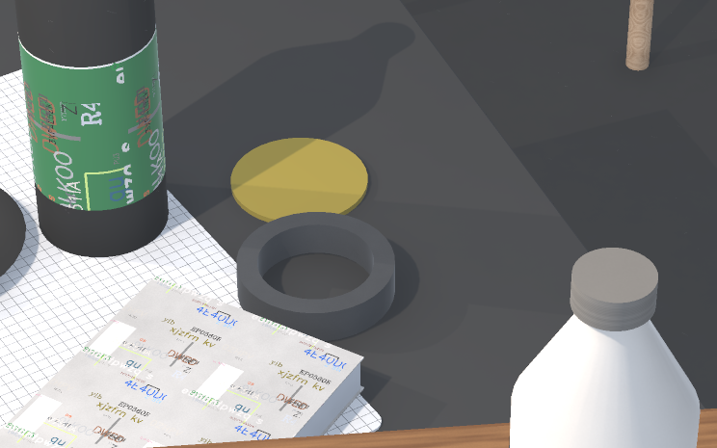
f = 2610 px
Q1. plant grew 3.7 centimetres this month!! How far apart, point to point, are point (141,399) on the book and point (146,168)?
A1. 18.8 centimetres

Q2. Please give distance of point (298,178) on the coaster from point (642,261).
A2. 90.1 centimetres

